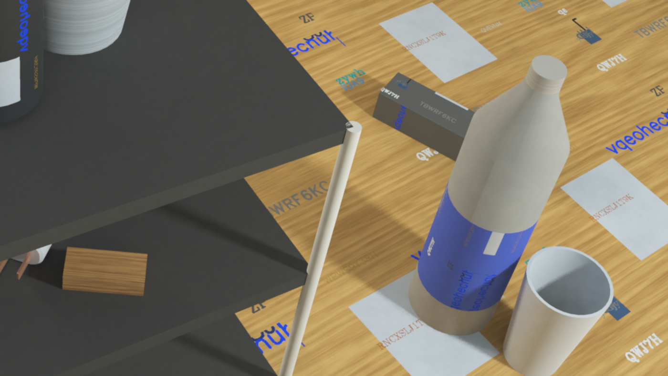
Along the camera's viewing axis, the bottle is 39.5 inches out.
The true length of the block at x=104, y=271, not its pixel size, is 2 inches.
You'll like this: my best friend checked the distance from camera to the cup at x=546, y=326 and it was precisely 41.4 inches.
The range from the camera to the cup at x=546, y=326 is 41.4 inches.
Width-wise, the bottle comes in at 3.4 inches.
